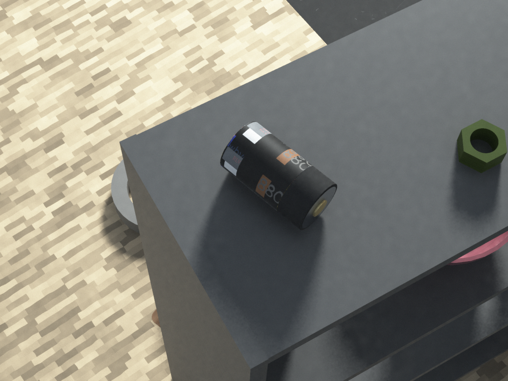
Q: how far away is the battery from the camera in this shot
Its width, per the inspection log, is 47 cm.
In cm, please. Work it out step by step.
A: 47 cm can't be right, so I'll go by the picture.
Actual size ≈ 3.2 cm
Edges: (260, 196), (295, 152)
Size in pixels = √((295 − 260)² + (196 − 152)²) = 56 px
Focal length ≈ 940 px
Distance = focal length × actual size ÷ size in pixels = 940 × 3.2 ÷ 56 = 53.7 cm
